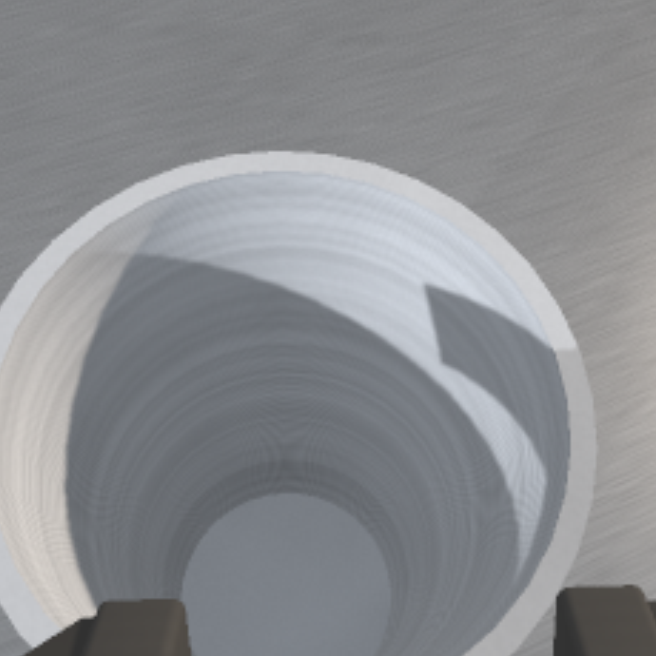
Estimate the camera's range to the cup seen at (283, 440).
The camera is separated from the cup seen at (283, 440) by 19.3 cm.

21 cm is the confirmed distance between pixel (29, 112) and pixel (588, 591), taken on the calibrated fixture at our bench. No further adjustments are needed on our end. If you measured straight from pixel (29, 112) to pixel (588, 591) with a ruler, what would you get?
Measured in 3D, the distance from pixel (29, 112) to pixel (588, 591) is 21 cm.

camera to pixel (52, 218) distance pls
Pixel (52, 218) has a depth from the camera of 23.7 cm.

